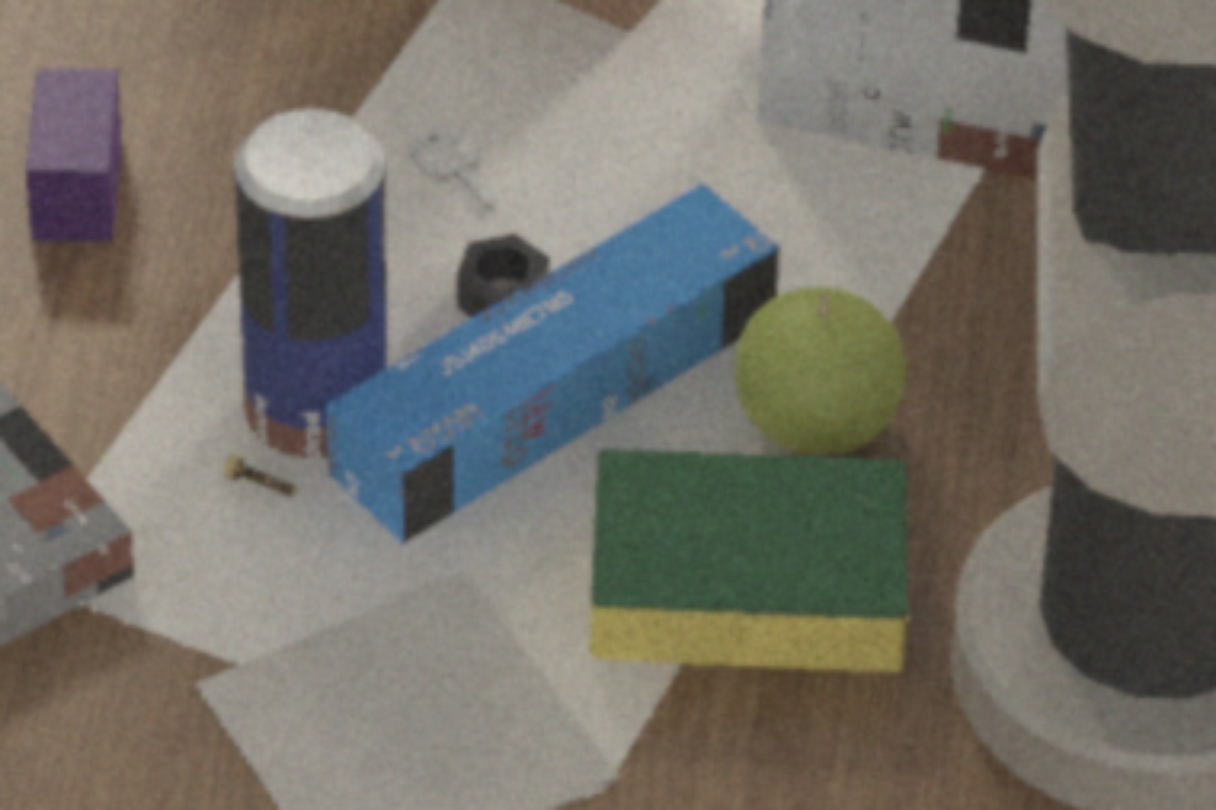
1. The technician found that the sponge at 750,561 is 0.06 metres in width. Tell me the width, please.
0.06 metres
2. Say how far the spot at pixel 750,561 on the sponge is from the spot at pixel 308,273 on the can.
0.14 metres
